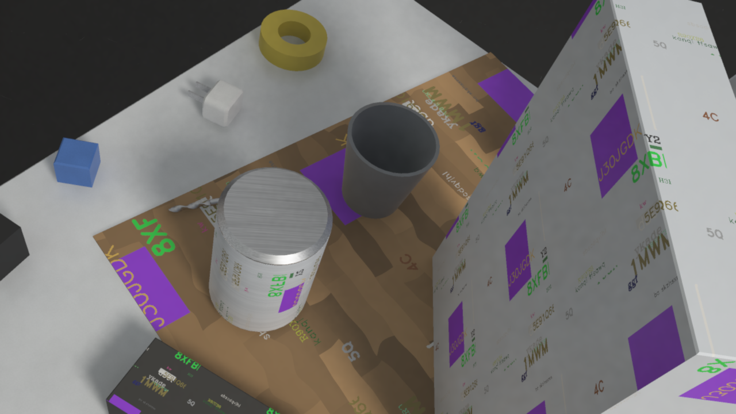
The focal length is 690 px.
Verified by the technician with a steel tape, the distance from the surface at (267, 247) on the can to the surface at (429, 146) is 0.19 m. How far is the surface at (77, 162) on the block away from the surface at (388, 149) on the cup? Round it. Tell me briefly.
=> 0.25 m
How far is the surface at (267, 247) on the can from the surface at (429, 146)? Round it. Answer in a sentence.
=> It's 0.19 m.
